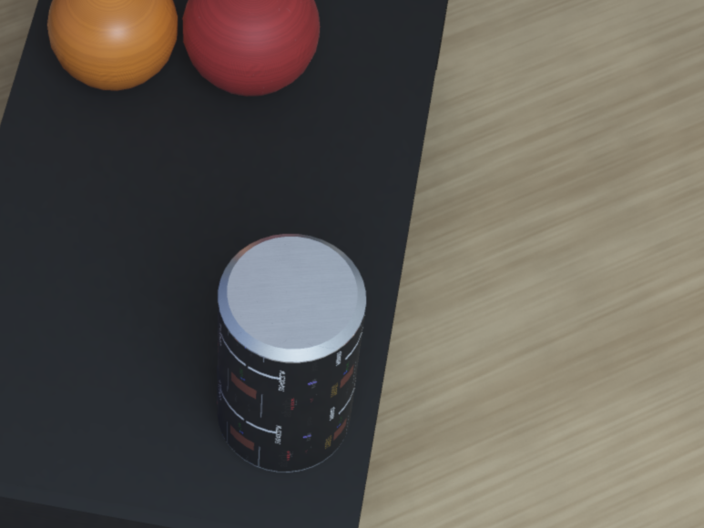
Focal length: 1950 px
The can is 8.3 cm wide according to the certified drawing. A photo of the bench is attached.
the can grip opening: 8.3 cm.
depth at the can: 111 cm.
